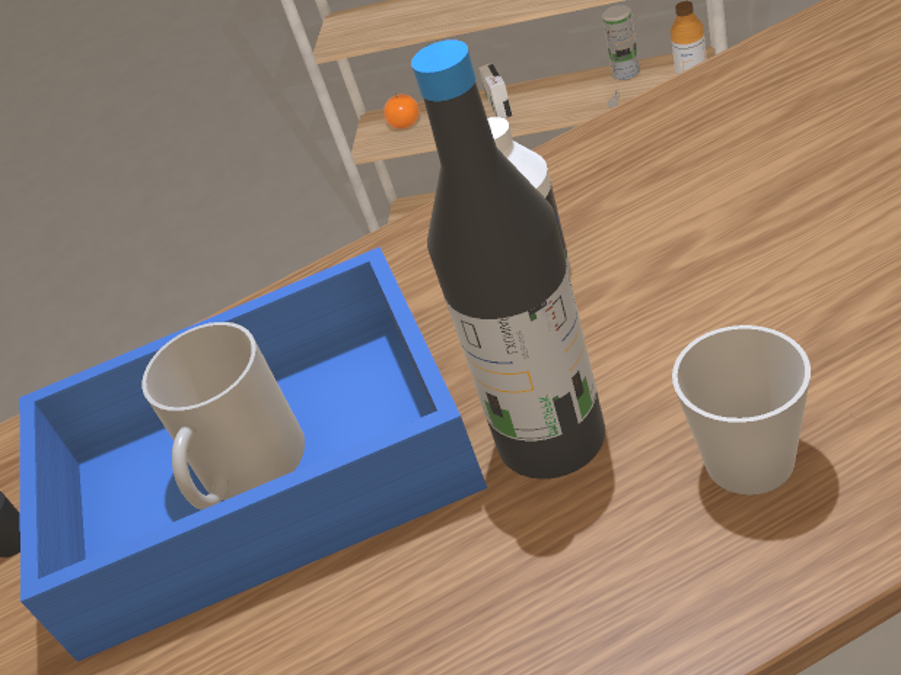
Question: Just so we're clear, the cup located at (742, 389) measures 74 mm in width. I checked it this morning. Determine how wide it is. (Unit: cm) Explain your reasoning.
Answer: True size ≈ 7.4 cm (your figure)
No estimate is needed, so the answer is 7.4 cm.
